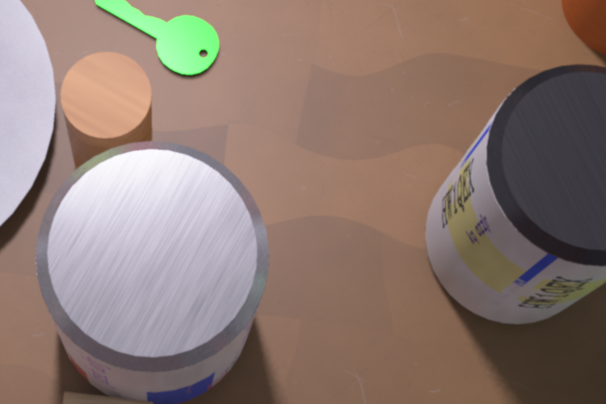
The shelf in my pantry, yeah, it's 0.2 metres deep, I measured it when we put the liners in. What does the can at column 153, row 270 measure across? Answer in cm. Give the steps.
Distance ≈ 45.8 cm
Endpoints: (37, 245), (261, 297)
Size in the image = √((261 - 37)² + (297 - 245)²) = 230 px
Focal length ≈ 1460 px
Physical size = distance × size in the image / focal length = 45.8 × 230 / 1460 = 7.2 cm
